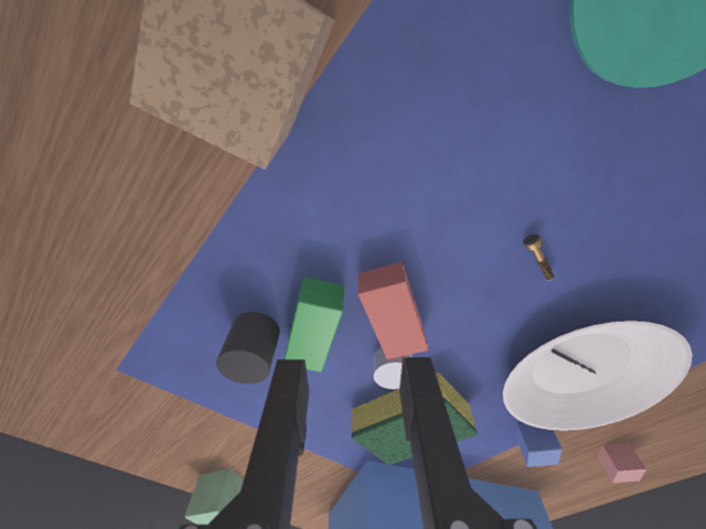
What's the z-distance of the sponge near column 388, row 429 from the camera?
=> 0.318 metres
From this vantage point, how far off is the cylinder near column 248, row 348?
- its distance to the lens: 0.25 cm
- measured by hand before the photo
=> 0.25 cm can't be right. It looks like about 0.248 metres.
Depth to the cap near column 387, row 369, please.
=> 0.287 metres
